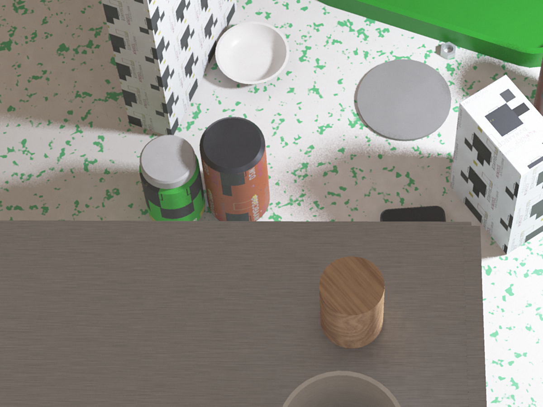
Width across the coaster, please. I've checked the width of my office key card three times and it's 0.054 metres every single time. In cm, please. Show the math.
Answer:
Depth: about 185.9 cm
Edge pixels: (357, 100), (450, 100)
Size in the image = 450 - 357 = 93 px
Focal length: about 1710 px
Actual size = depth * size in the image / focal length = 185.9 * 93 / 1710 = 10.1 cm
